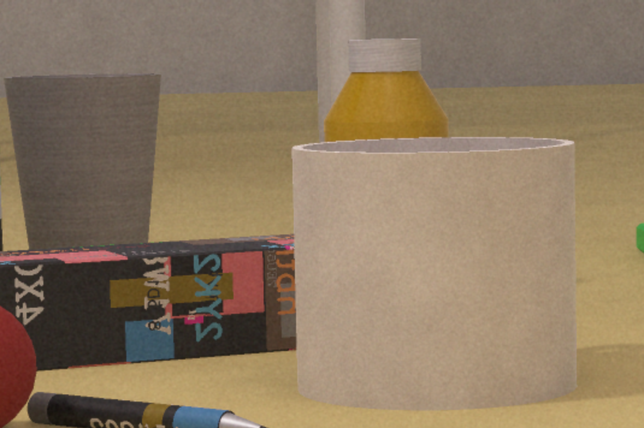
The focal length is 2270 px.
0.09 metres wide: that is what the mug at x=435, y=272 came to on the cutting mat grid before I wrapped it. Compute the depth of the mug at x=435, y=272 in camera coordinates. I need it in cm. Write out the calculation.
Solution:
True span = 9.0 cm (as stated)
Opposite edges: (295, 274), (574, 272)
Span in the image = √((574 − 295)² + (274 − 272)²) = 279 px
Depth = focal length × true span / span in the image = 2270 × 9.0 / 279 = 73.2 cm
